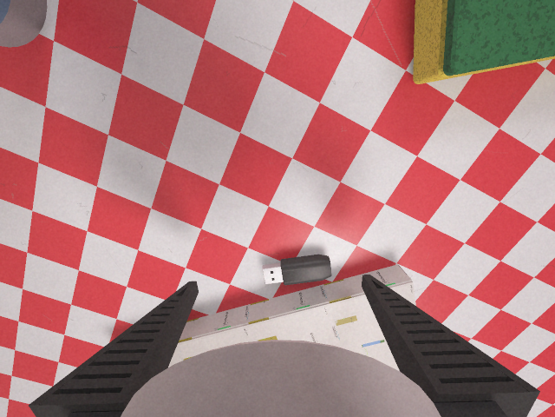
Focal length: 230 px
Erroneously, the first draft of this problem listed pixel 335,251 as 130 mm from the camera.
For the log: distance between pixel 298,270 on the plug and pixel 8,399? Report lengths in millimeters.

275

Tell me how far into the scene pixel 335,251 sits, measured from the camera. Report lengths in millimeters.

149

